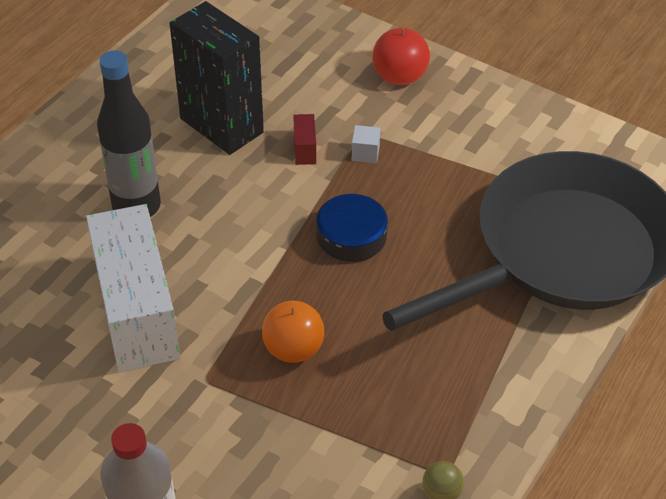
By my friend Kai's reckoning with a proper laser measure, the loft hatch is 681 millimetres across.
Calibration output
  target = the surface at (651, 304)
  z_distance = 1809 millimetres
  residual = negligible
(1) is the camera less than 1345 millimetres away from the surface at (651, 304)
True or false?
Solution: False
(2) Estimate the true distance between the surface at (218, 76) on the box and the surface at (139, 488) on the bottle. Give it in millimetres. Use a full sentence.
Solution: Going straight from the surface at (218, 76) on the box to the surface at (139, 488) on the bottle covers 419 millimetres.
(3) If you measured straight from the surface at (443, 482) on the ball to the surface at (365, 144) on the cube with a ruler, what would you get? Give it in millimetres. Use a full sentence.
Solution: The Euclidean distance from the surface at (443, 482) on the ball to the surface at (365, 144) on the cube measures 359 millimetres.
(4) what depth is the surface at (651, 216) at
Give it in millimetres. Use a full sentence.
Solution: In camera coordinates, the surface at (651, 216) has a depth of 1112 millimetres.
